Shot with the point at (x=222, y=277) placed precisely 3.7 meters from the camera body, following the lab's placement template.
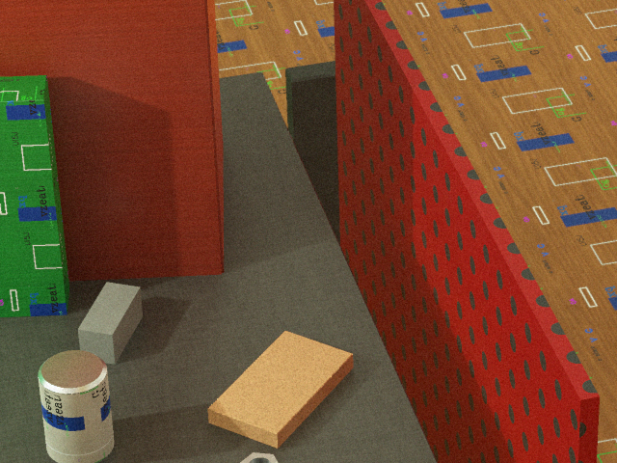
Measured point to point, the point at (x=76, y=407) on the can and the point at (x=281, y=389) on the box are 0.3 meters apart.
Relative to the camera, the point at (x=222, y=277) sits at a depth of 3.7 meters.
